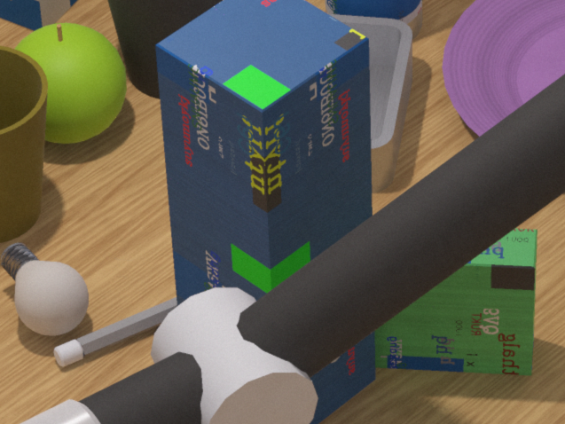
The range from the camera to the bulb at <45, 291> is 1.5 m.
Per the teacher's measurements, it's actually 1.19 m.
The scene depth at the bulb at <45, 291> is 1.19 m.
